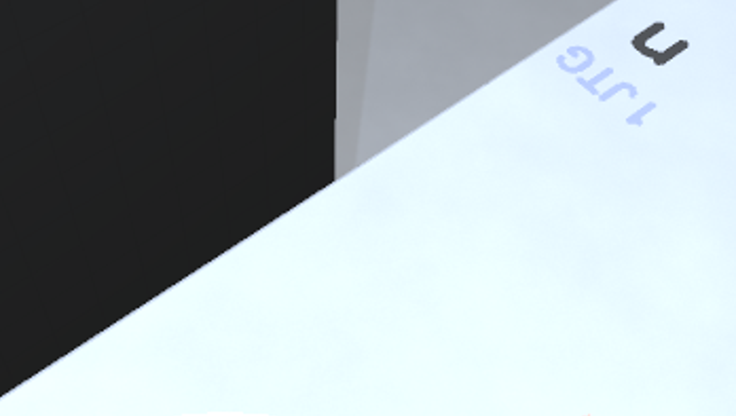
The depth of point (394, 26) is 1327 mm.
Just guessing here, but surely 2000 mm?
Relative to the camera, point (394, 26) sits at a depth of 1327 mm.
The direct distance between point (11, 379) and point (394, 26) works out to 701 mm.
